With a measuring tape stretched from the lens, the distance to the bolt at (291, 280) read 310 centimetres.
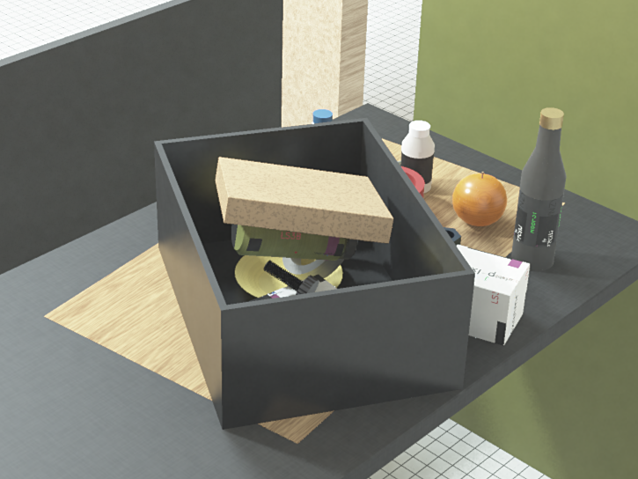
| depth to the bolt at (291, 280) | 310 centimetres |
